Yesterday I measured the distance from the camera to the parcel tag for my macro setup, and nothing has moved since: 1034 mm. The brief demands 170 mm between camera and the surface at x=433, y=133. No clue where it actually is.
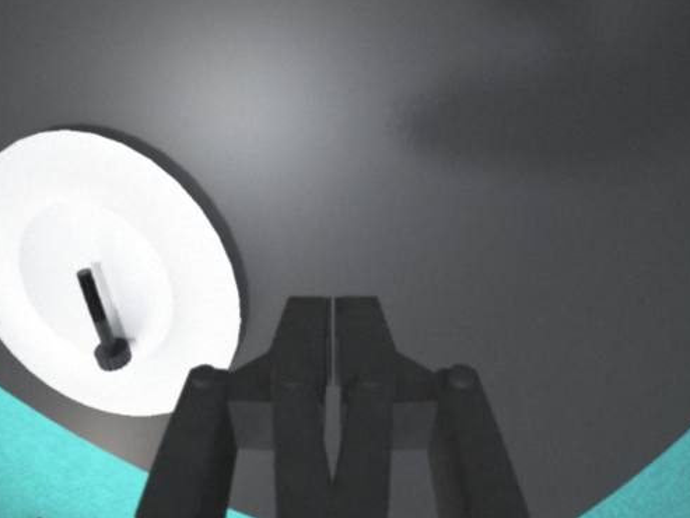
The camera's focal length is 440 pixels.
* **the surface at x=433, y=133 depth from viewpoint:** 243 mm
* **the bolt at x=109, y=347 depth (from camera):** 280 mm
